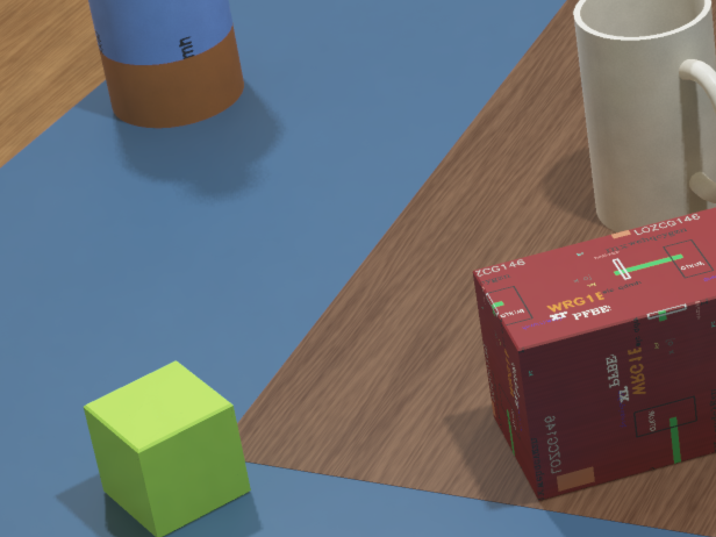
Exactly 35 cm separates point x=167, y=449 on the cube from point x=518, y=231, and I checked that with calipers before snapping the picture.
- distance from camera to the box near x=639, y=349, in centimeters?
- 150.5 cm.
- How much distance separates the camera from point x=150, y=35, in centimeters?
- The depth is 193.9 cm.
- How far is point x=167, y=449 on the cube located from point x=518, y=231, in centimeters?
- I get 35 cm.
